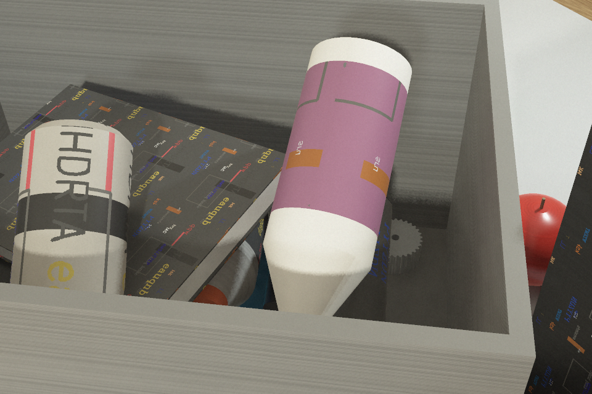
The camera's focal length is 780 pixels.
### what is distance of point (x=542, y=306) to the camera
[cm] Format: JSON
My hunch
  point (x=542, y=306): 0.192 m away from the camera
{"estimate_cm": 48.7}

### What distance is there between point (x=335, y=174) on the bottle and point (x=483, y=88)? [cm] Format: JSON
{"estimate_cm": 14.2}

